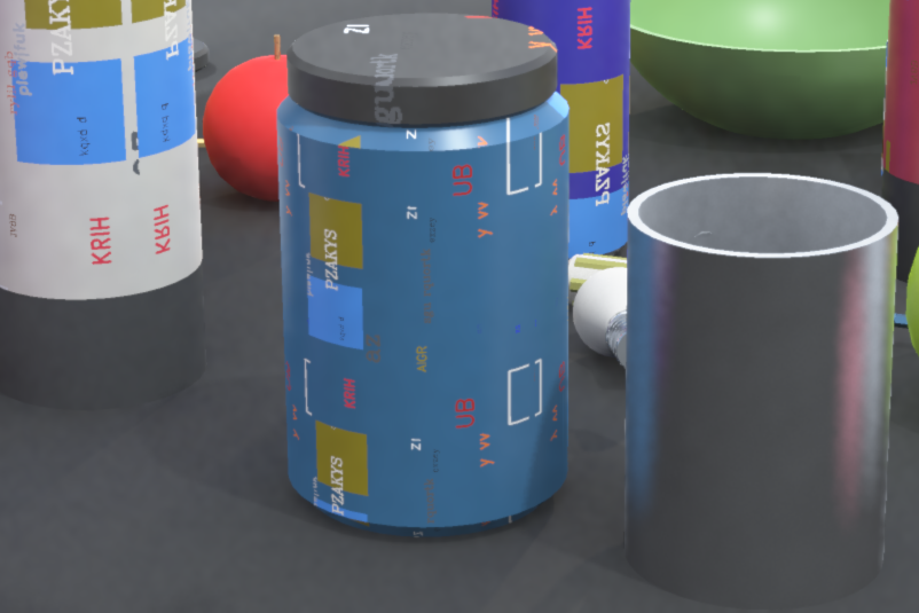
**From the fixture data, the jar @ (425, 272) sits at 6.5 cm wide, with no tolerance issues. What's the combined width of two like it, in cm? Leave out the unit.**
13

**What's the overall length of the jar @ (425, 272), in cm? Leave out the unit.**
12.1

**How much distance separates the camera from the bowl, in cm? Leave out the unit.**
96

